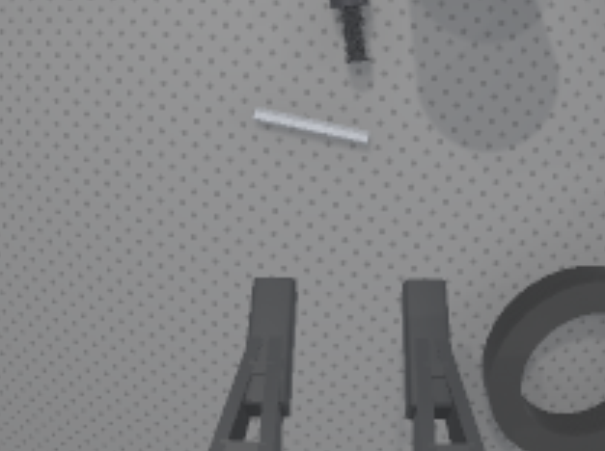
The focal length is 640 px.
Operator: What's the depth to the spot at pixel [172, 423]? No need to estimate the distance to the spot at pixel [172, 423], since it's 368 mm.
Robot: 368 mm
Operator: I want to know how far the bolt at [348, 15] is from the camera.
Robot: roughly 280 mm
